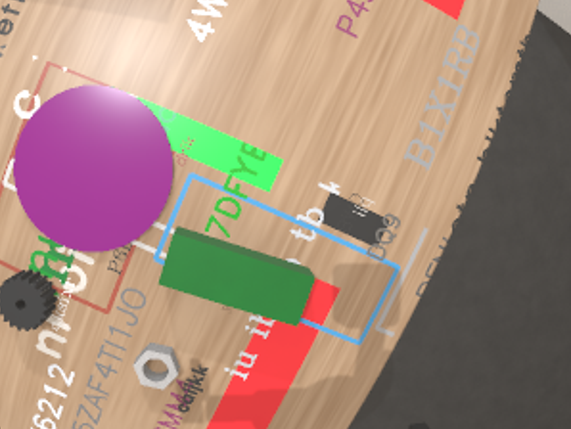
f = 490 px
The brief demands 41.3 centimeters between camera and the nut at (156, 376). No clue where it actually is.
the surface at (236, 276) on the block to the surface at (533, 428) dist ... 158.7 centimeters
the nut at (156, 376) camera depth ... 29.8 centimeters
